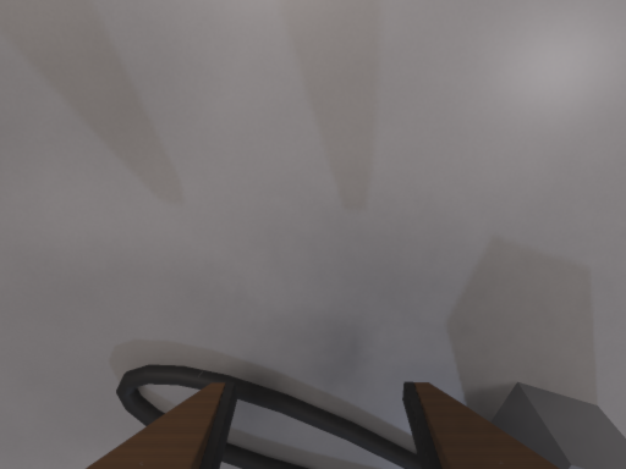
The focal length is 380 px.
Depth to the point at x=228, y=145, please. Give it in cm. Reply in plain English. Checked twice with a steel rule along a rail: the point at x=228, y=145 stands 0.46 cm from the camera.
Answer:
I think there's been a mix-up: it looks like 9.8 cm, not 0.46 cm.
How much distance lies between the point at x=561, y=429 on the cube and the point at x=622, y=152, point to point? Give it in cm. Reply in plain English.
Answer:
It comes to 7.7 cm.
